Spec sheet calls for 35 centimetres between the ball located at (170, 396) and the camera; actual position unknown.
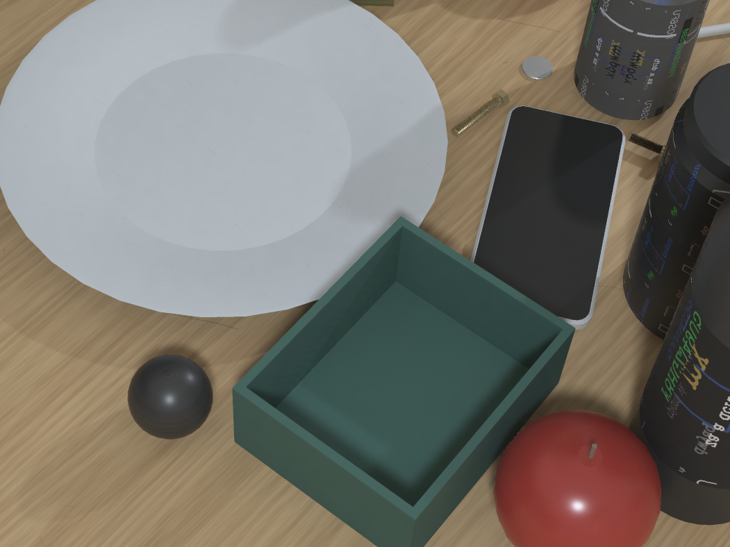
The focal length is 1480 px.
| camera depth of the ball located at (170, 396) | 73 centimetres. |
